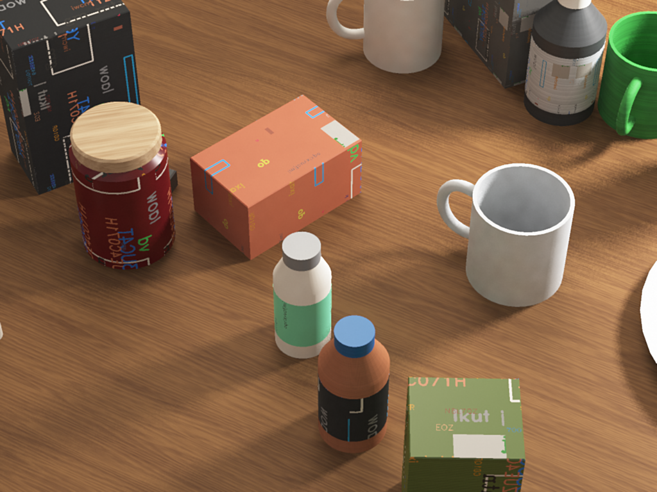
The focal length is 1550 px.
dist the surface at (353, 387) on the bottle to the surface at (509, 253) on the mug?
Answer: 19.9 cm
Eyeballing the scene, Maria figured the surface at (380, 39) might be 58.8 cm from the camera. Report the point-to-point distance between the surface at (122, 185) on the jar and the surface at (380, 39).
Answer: 35.3 cm
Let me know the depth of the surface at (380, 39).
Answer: 148.4 cm
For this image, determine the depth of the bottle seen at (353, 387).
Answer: 113.9 cm
